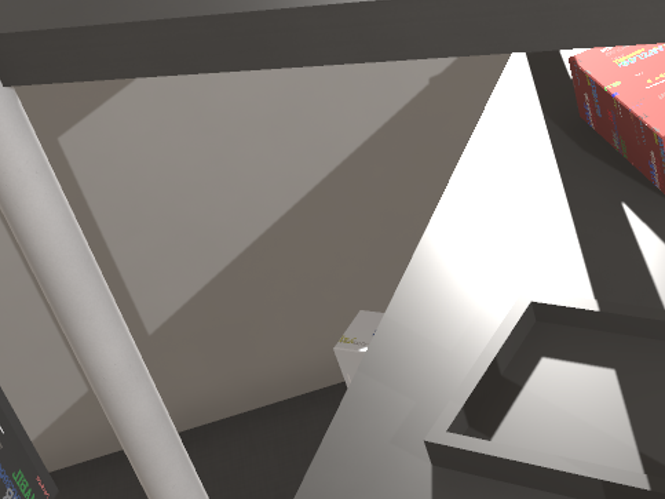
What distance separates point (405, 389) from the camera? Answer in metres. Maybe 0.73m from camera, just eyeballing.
0.626
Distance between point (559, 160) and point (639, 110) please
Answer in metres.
0.067
